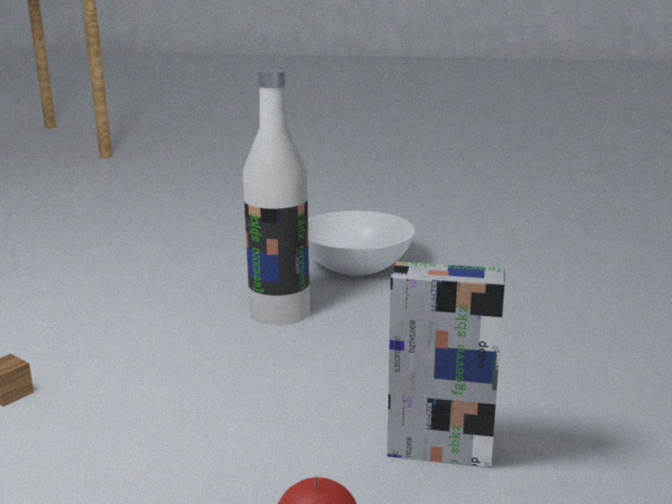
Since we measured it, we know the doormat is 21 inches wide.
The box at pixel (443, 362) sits 27 inches from the camera.
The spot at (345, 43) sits 131 inches from the camera.
